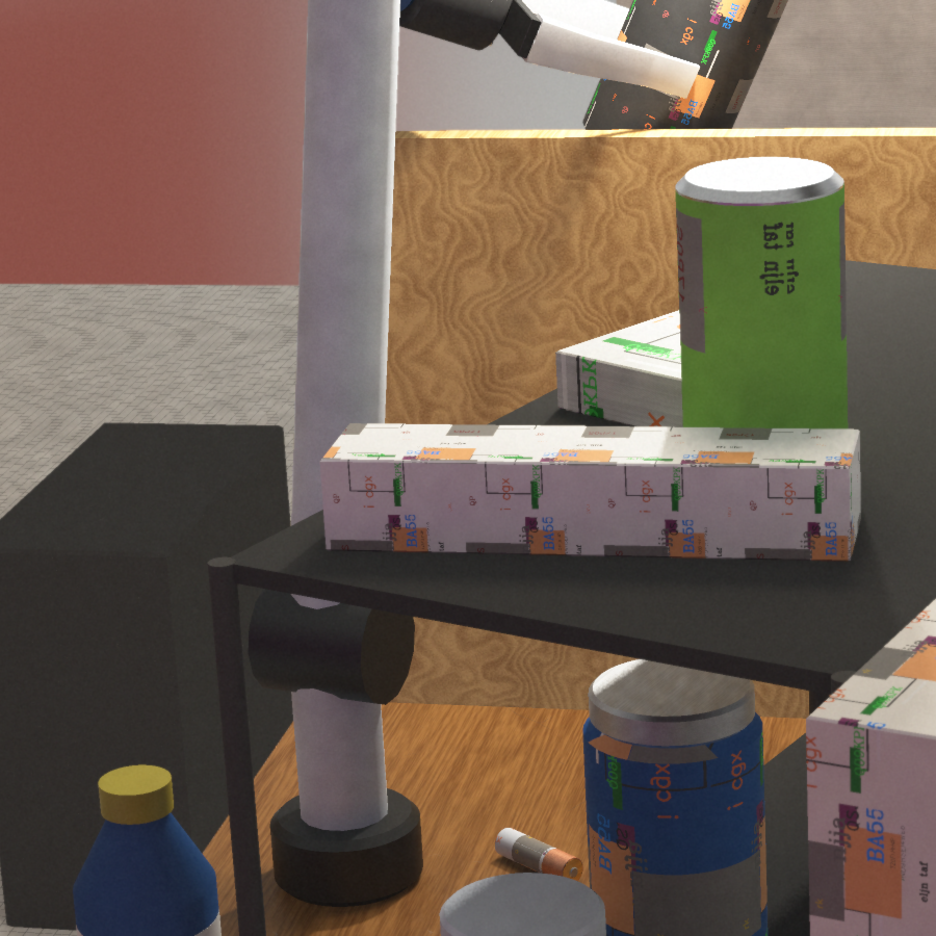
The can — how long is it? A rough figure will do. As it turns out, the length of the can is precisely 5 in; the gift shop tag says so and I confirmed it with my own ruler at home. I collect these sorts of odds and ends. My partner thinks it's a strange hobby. 5 in
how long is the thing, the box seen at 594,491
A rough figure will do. about 9 in
